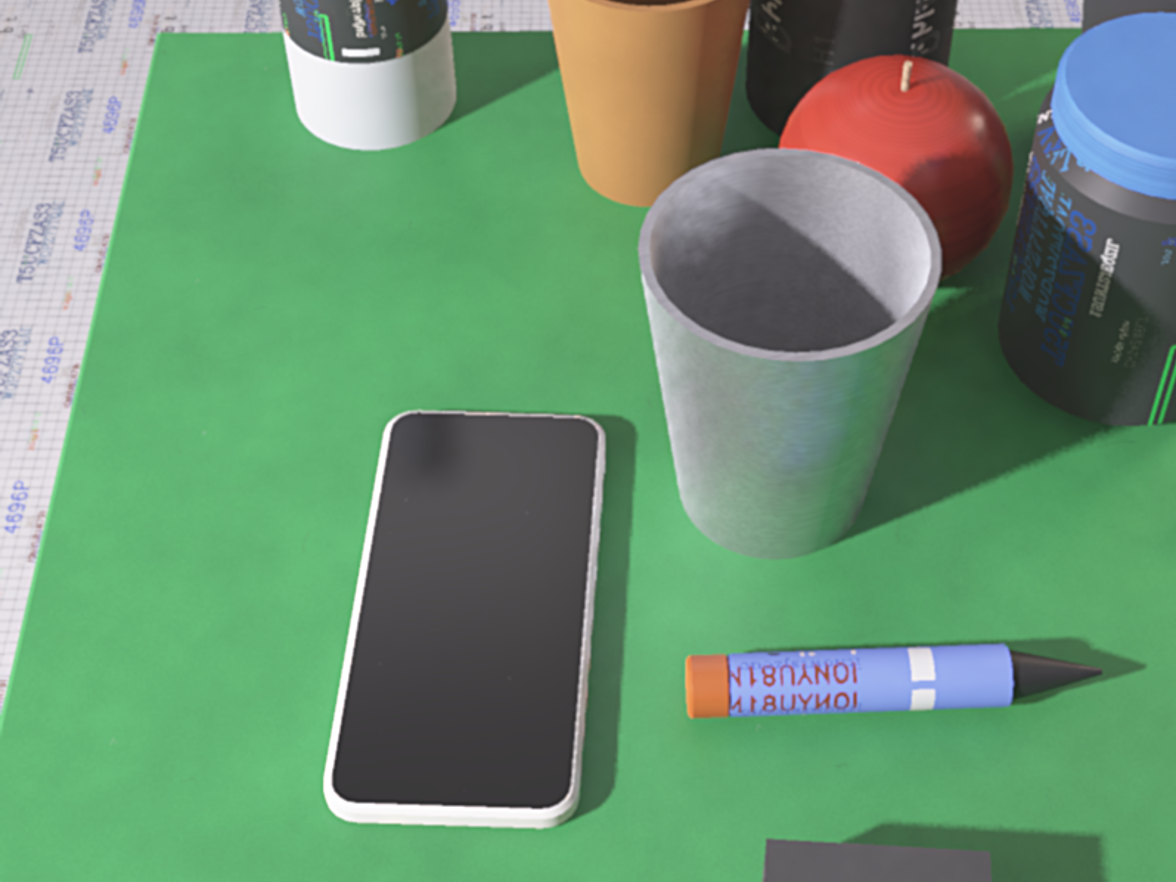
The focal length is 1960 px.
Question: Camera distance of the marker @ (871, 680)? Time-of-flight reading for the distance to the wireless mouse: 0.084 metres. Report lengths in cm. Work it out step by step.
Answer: Real size ~ 12.0 cm
Opposite edges: (686, 687), (1100, 671)
Size in pixels = sqrt((1100 - 686)**2 + (687 - 671)**2) = 414 px
Distance from the camera = focal length * real size / size in pixels = 1960 * 12.0 / 414 = 56.8 cm
